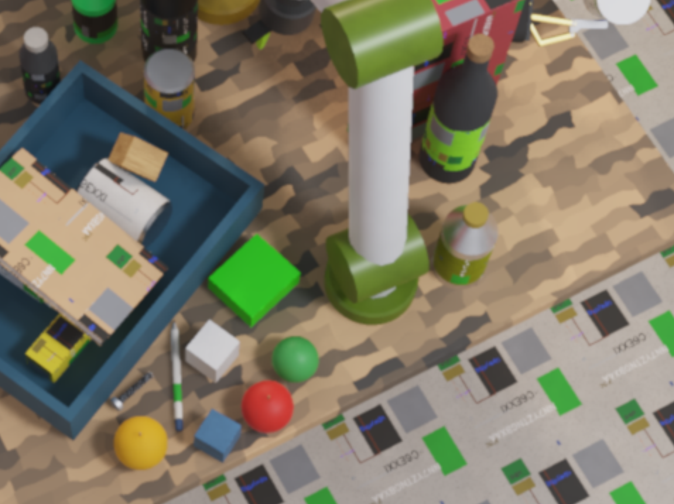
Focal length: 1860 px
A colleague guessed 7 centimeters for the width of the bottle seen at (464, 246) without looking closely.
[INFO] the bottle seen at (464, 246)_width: 6 centimeters
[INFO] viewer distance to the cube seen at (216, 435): 228 centimeters
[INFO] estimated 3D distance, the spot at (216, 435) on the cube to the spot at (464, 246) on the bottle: 38 centimeters
